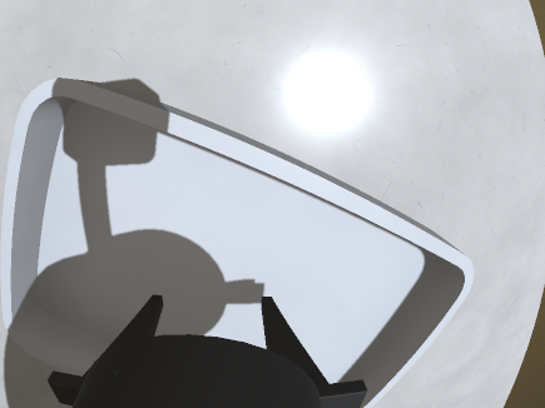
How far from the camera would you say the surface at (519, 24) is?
13.4 cm.
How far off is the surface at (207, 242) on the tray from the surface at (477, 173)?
16.5 cm.
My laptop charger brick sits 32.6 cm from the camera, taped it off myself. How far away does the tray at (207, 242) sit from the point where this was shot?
14.8 cm.
